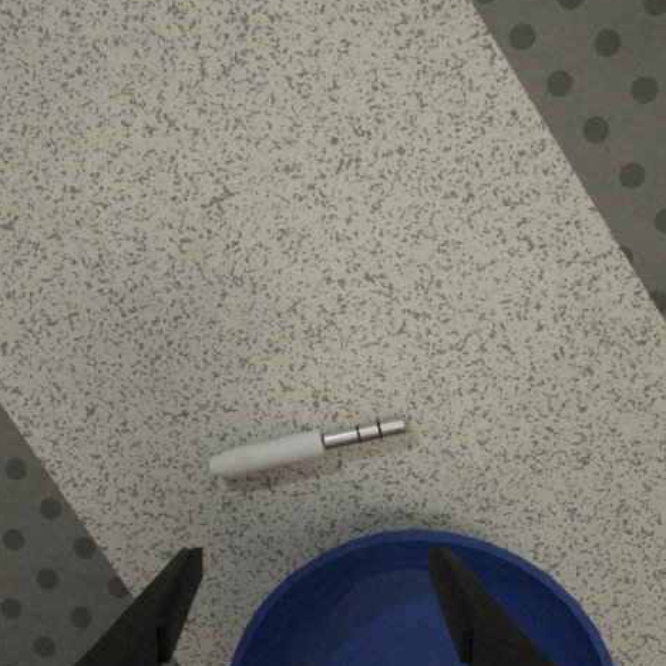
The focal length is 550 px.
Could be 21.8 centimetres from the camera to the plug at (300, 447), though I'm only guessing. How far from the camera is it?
Looks like 19.2 centimetres.
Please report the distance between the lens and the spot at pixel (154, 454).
Somewhere near 20.4 centimetres.
